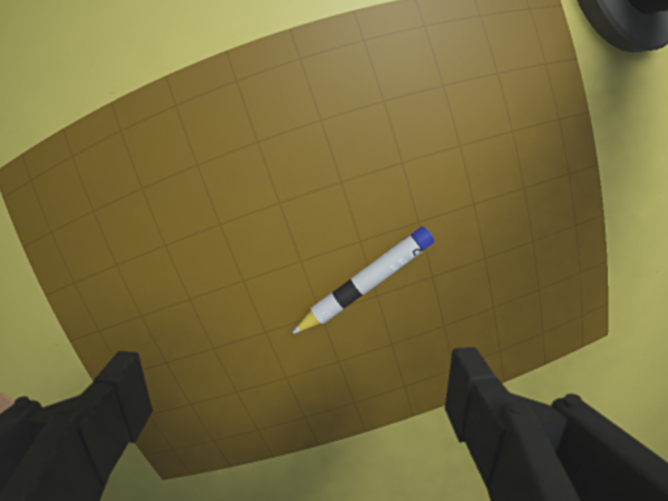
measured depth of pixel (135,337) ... 23.8 centimetres
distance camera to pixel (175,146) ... 20.8 centimetres
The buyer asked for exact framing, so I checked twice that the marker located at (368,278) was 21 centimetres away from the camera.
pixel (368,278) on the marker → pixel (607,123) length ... 17.6 centimetres
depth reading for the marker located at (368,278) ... 21 centimetres
